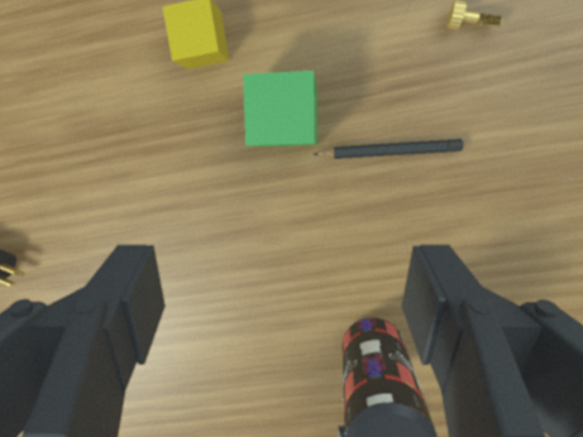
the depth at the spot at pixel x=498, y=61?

32.4 centimetres

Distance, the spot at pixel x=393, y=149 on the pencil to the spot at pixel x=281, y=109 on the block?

9.9 centimetres

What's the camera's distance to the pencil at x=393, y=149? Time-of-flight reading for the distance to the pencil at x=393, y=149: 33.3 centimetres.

33.3 centimetres

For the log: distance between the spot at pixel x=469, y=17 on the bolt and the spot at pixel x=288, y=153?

17.1 centimetres

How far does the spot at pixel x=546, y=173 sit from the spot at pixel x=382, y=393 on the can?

22.1 centimetres

